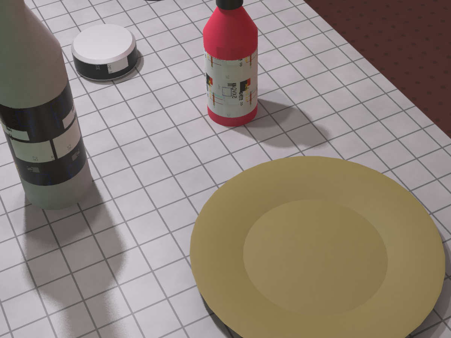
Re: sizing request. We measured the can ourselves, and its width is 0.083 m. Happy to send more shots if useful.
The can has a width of 0.083 m.
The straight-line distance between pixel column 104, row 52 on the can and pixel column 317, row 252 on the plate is 0.392 m.
